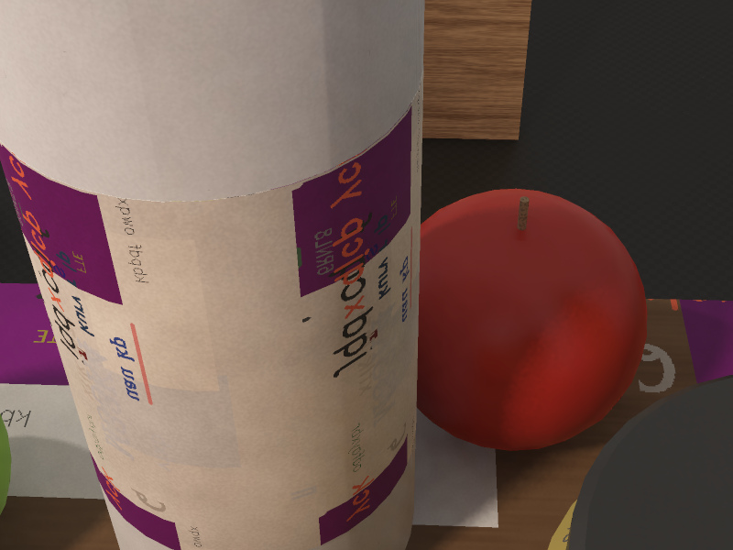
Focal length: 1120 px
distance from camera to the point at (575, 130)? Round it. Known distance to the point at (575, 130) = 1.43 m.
1.43 m

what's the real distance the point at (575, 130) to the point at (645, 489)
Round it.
1.34 m

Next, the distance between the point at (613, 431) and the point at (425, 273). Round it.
0.07 m

